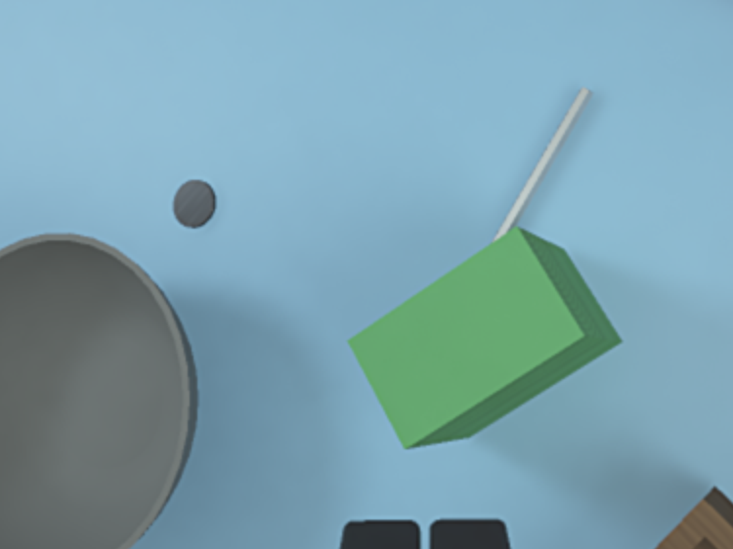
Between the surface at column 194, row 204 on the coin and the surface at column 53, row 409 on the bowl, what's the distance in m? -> 0.111
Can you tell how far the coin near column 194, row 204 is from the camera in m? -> 0.434
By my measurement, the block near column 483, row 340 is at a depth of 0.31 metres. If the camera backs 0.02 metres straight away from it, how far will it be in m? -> 0.33
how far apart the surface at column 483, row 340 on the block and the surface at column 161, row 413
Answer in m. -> 0.175
